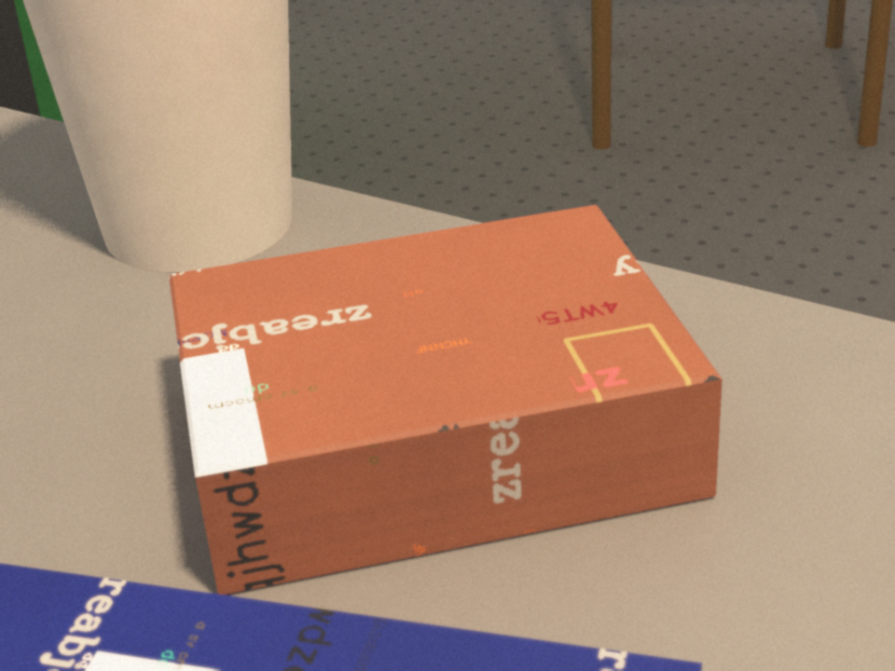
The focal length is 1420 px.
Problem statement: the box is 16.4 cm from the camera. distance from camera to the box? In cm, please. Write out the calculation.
Distance ≈ 16.4 cm (from the question)
No estimate is needed, so the answer is 16.4 cm.
